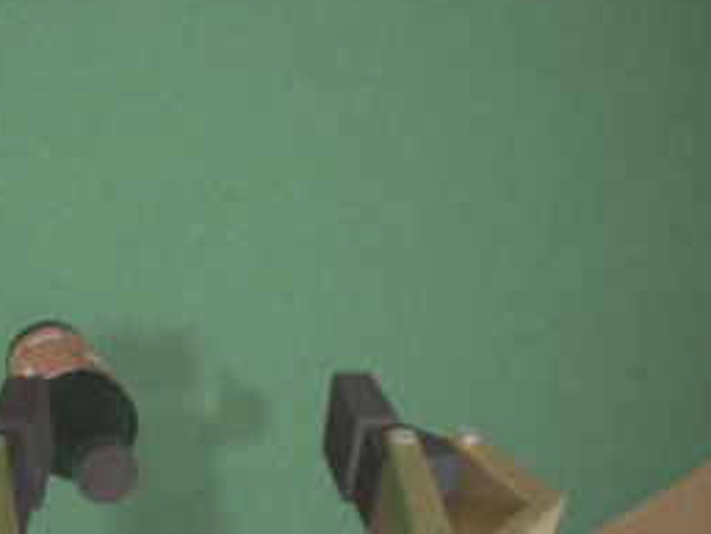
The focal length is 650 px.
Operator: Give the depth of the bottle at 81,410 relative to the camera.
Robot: Roughly 281 mm.
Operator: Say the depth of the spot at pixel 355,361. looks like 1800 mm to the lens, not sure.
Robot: Roughly 540 mm.
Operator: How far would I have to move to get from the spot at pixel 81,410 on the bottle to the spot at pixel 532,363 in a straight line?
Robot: Roughly 517 mm.
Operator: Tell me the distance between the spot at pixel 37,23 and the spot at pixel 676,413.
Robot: Roughly 1009 mm.
